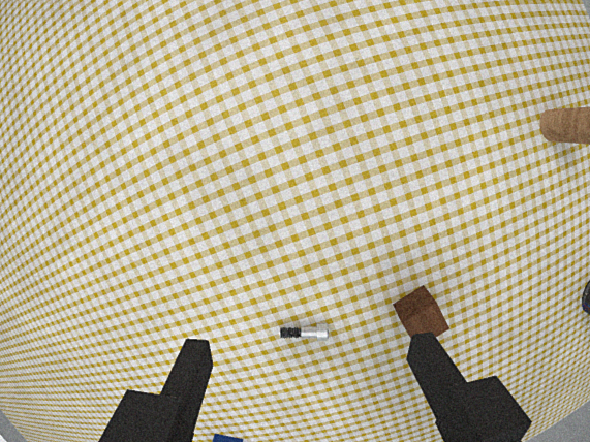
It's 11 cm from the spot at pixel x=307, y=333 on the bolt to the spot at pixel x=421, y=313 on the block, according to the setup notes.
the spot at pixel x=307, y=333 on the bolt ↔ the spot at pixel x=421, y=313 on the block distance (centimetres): 11
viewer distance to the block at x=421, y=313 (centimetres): 24.7
